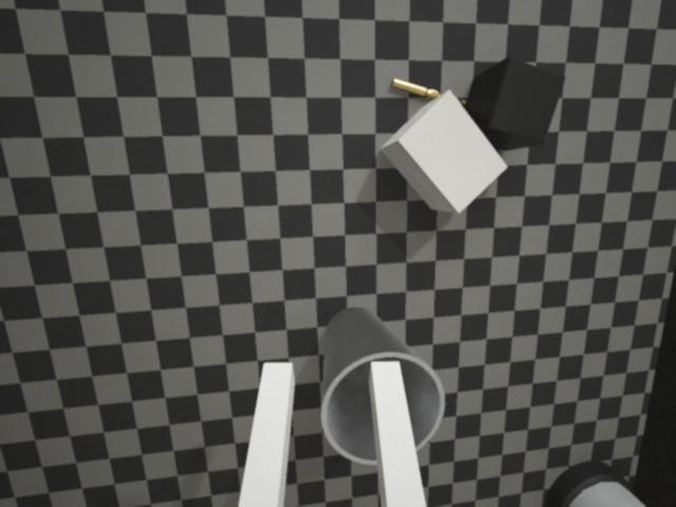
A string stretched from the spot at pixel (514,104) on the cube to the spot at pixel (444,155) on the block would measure 6 centimeters.
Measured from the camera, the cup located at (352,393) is 24.3 centimeters away.
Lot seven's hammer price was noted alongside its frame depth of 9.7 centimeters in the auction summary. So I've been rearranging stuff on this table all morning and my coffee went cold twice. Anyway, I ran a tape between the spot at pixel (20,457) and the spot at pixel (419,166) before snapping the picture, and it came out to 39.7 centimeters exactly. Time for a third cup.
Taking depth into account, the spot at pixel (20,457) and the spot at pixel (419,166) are 39.7 centimeters apart.
